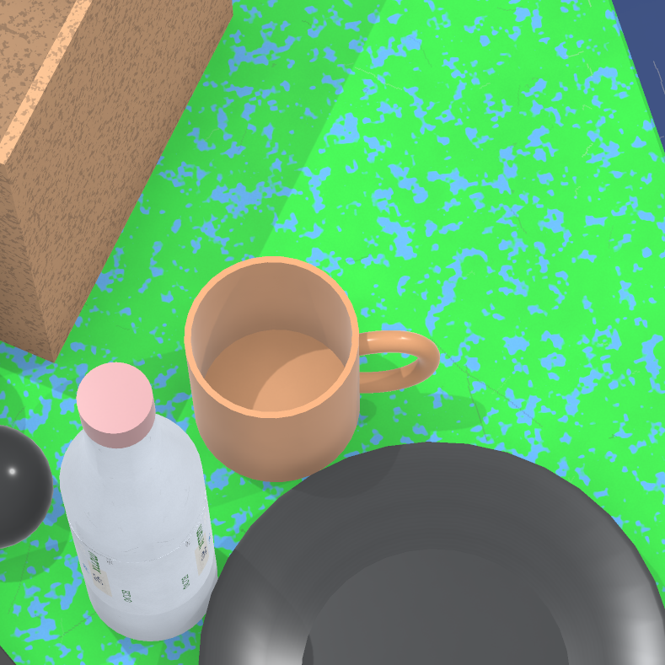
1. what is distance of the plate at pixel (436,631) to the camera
1.49 metres
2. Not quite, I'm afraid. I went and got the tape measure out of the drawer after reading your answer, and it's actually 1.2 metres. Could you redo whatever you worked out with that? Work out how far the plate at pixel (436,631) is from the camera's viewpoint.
1.2 metres
